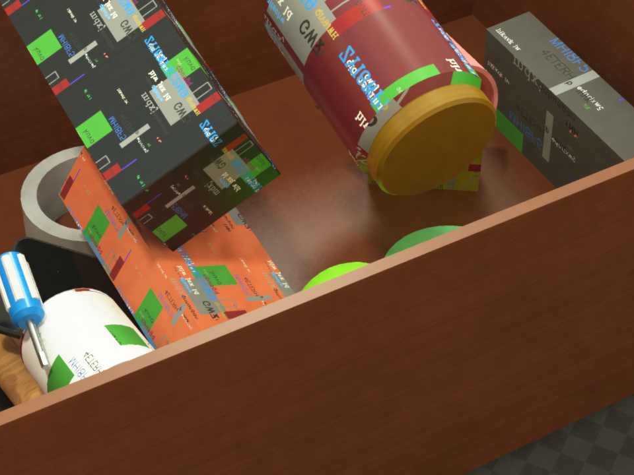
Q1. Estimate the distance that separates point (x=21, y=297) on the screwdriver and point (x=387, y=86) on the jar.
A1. 244 millimeters

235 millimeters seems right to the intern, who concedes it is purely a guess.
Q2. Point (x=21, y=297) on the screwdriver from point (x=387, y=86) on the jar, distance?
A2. 244 millimeters

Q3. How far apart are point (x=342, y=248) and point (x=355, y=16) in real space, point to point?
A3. 247 millimeters

